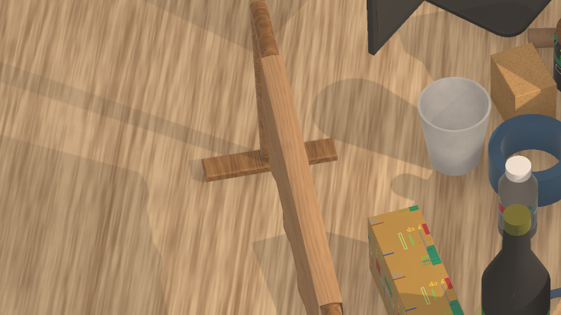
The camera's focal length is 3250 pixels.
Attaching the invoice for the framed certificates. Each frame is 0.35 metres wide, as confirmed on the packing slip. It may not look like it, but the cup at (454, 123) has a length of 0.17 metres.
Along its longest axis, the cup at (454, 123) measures 0.17 metres.
